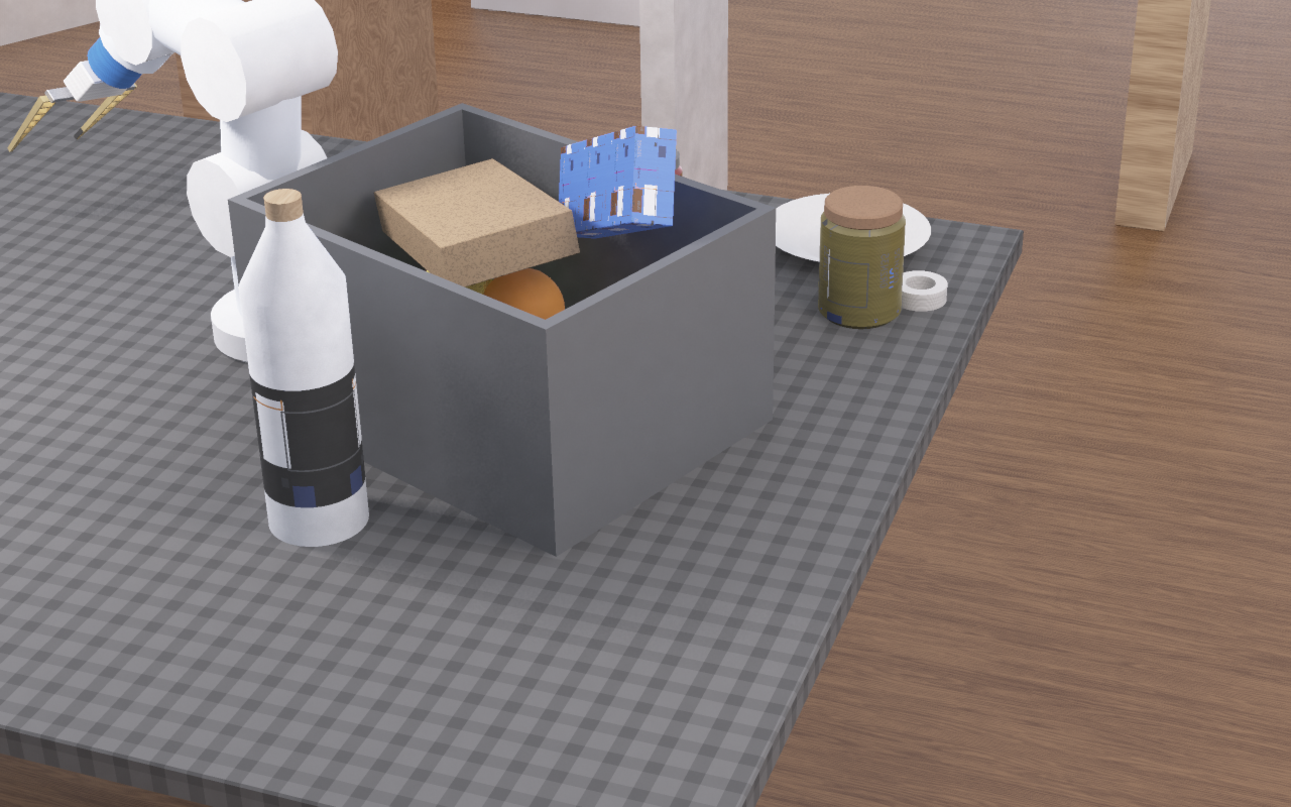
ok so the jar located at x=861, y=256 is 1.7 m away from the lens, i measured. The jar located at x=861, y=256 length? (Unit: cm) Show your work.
Depth = 170.0 cm (given)
Endpoints: (859, 328), (863, 186)
Span in pixels = √((863 - 859)² + (328 - 186)²) = 142 px
Focal length ≈ 2080 px
True span = depth · span in pixels / focal length = 170.0 · 142 / 2080 = 11.6 cm
